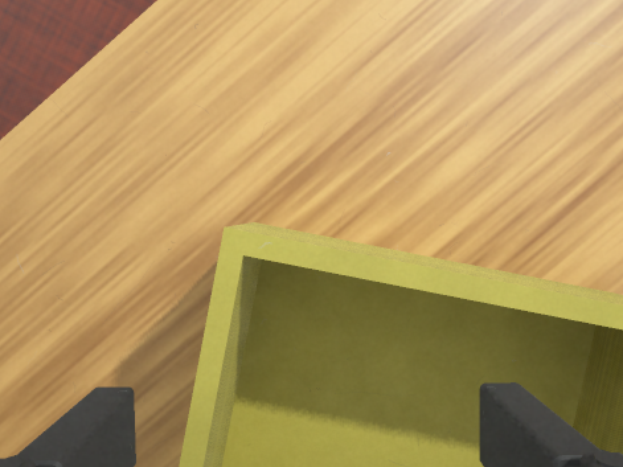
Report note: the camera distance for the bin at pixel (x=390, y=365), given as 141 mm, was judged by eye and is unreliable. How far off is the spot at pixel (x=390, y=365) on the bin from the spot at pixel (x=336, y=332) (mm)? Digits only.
24

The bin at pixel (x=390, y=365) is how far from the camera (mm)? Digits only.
192

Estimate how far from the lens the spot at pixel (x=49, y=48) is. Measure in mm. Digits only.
189

